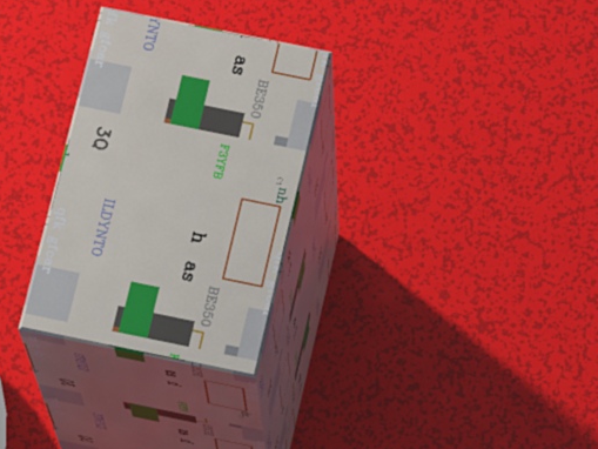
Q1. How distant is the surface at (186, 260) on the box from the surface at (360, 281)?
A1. 17.3 centimetres

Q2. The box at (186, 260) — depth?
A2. 90.9 centimetres

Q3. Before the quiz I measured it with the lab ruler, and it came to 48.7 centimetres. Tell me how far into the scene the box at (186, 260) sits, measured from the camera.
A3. 48.7 centimetres

